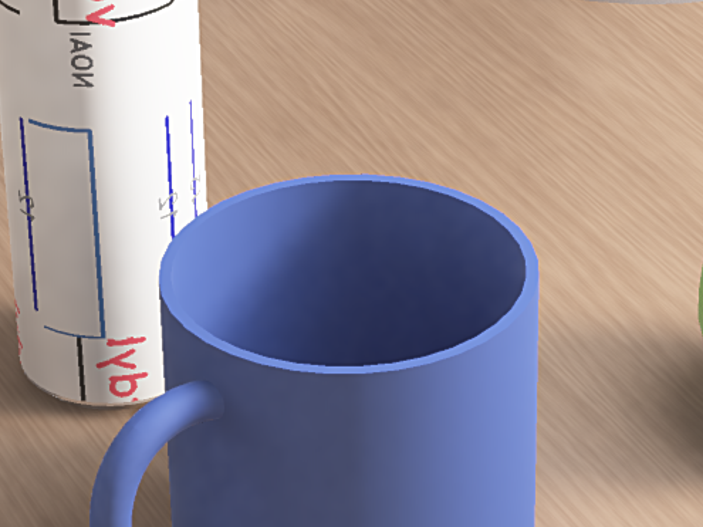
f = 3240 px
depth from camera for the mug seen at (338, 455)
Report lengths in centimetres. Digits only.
75.1
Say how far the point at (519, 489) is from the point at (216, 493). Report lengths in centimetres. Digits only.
7.4
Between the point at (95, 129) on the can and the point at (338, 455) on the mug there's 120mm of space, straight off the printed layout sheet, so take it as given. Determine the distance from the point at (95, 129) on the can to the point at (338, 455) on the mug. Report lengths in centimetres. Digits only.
12
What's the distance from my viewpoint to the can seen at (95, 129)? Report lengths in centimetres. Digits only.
79.5
